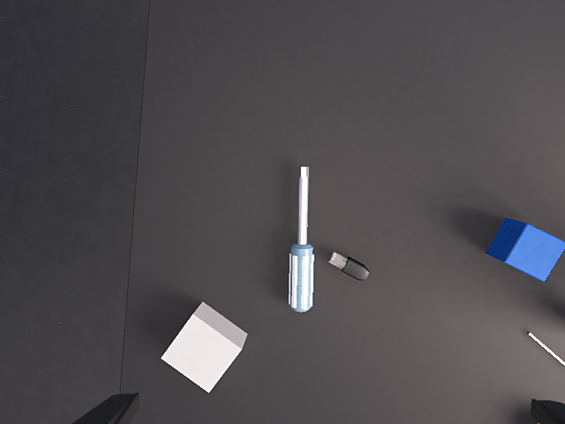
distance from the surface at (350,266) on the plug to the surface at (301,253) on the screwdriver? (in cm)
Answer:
5
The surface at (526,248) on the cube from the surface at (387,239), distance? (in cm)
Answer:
11.7
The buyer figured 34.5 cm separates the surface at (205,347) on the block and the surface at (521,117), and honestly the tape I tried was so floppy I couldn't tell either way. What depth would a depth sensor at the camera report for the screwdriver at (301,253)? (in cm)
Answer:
35.9
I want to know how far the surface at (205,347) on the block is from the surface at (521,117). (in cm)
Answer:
36.9
